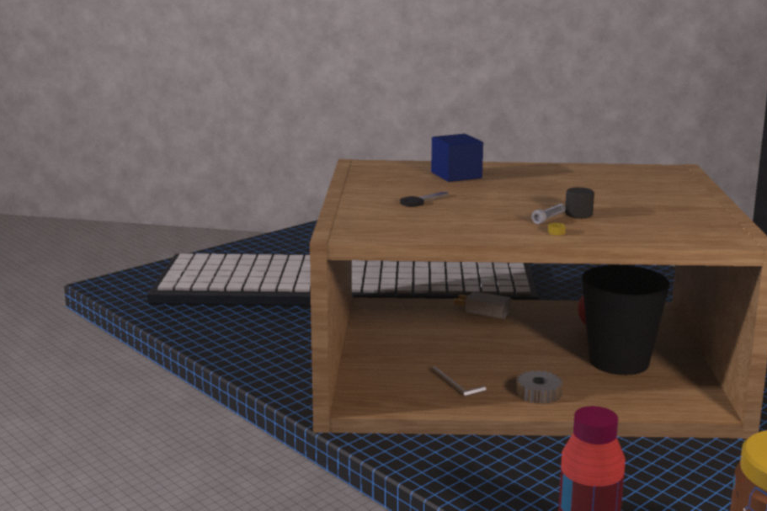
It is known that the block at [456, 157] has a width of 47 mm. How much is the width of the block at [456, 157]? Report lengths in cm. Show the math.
True size ≈ 4.7 cm, as given
So the width is 4.7 cm.
